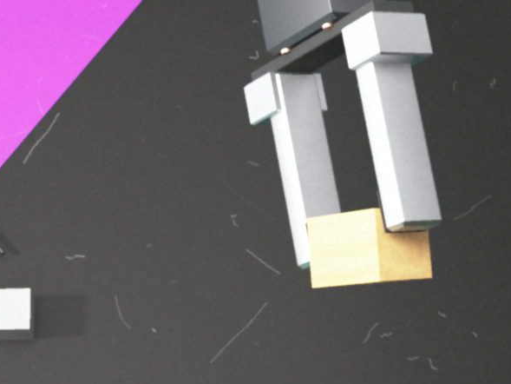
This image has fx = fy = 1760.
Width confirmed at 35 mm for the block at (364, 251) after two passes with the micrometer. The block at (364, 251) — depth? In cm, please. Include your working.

Physical size: about 3.5 cm (your figure)
Edges: (366, 210), (372, 283)
Size in pixels = sqrt((372 - 366)^2 + (283 - 210)^2) = 73 px
Depth = focal length * physical size / size in pixels = 1760 * 3.5 / 73 = 84.4 cm
